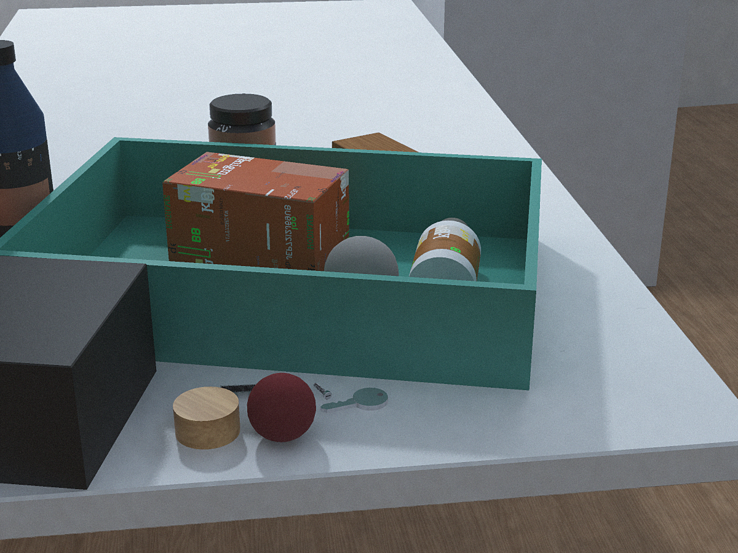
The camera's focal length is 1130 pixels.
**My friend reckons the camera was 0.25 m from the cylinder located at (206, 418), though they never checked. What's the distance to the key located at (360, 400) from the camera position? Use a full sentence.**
Along the camera's viewing axis, the key located at (360, 400) is 0.744 m out.

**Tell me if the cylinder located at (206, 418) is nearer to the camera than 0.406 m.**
No

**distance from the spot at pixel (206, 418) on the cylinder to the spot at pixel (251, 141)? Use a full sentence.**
The direct distance between the spot at pixel (206, 418) on the cylinder and the spot at pixel (251, 141) works out to 0.385 m.

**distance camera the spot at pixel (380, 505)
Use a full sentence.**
In camera coordinates, the spot at pixel (380, 505) has a depth of 0.69 m.

